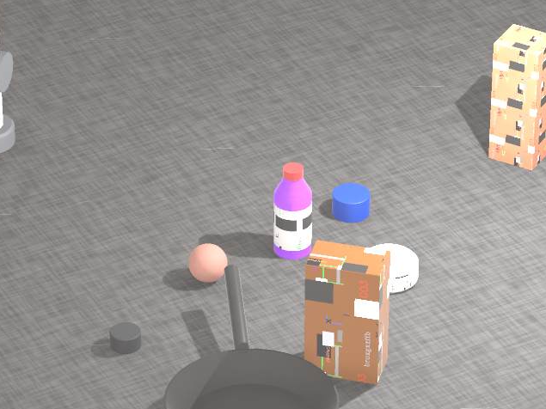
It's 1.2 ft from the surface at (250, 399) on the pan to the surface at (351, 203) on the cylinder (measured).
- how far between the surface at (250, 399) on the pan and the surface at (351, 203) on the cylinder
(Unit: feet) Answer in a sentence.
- In the real scene, the surface at (250, 399) on the pan and the surface at (351, 203) on the cylinder are separated by 1.2 ft, point to point.
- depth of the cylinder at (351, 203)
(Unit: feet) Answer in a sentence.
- The range from the camera to the cylinder at (351, 203) is 12.9 ft.
